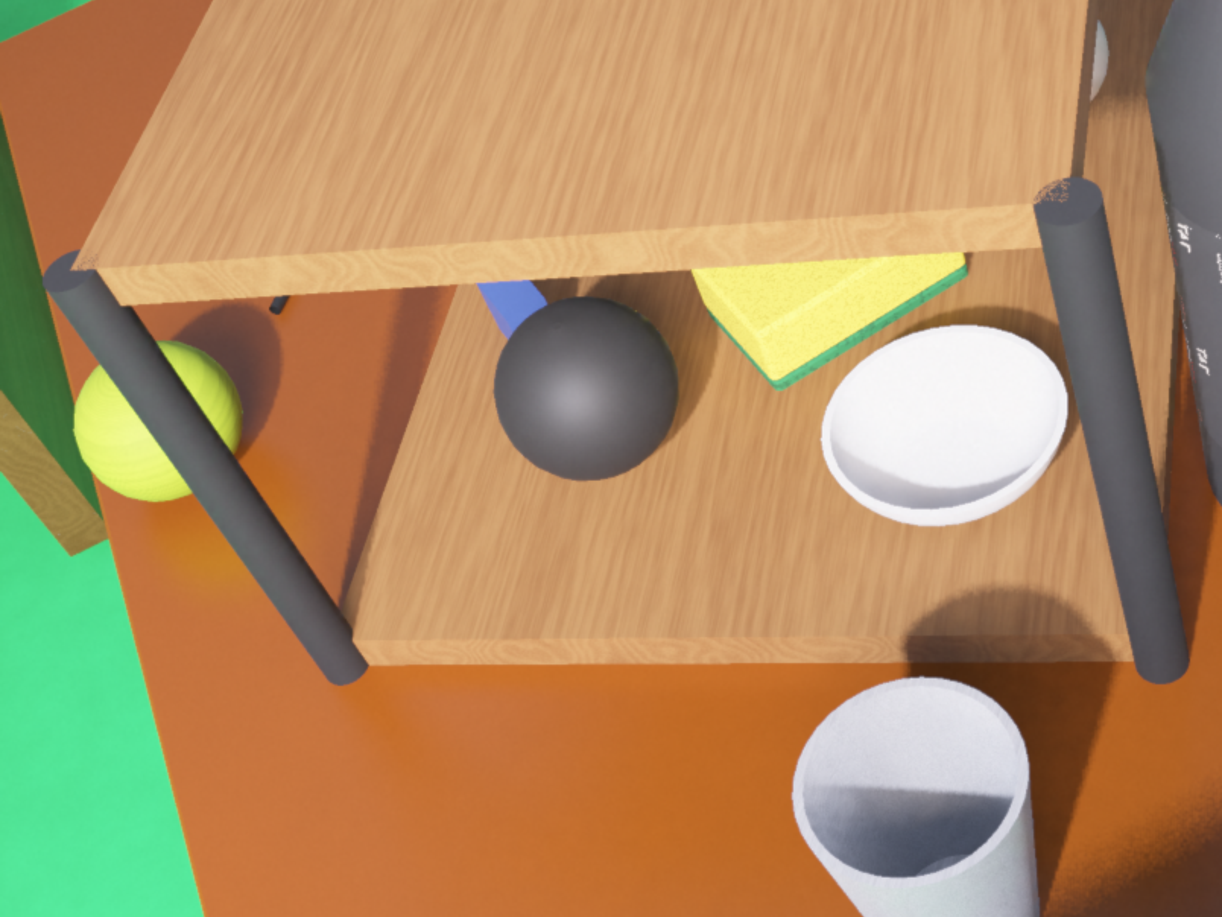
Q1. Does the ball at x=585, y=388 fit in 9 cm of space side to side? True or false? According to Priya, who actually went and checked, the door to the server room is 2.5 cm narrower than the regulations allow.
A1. True.

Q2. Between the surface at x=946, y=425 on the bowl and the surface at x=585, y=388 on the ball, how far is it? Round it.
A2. My estimate is 14 cm.

